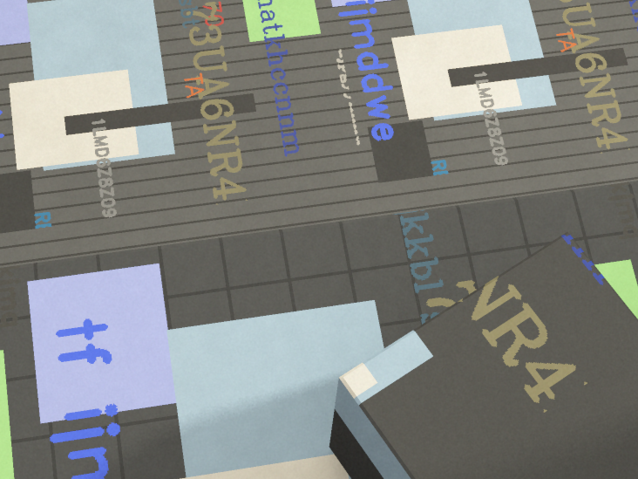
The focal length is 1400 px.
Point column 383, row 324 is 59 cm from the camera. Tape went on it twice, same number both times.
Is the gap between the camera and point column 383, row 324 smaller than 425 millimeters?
no

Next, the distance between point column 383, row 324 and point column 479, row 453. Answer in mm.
123 millimeters

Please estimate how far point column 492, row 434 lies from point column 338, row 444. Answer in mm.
87 millimeters

